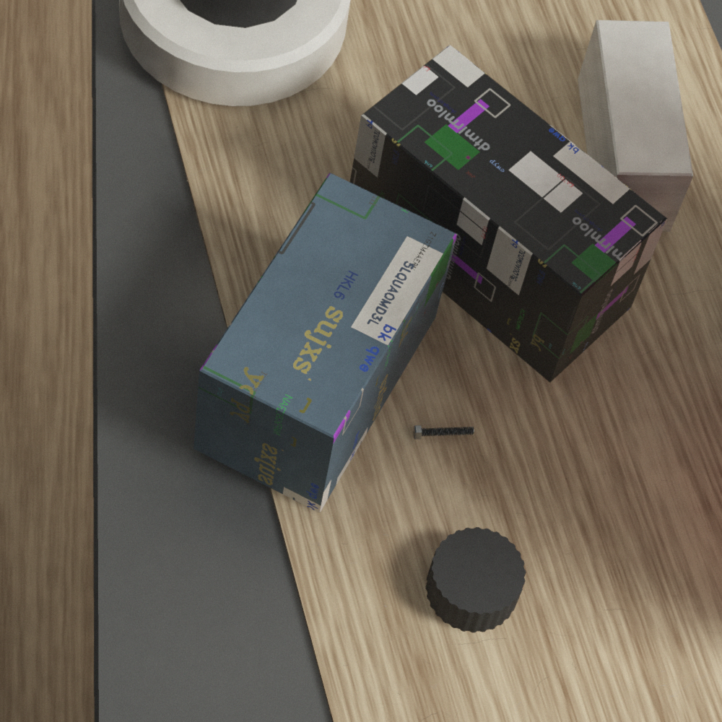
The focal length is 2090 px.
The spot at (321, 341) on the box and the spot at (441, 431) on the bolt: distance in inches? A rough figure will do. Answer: 4 inches
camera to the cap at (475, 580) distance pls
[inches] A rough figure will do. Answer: 35 inches
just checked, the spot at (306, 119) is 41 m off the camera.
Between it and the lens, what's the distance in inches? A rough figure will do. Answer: 41 m can't be right. It looks like about 41 inches.
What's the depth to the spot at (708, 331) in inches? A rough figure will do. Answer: 39 inches
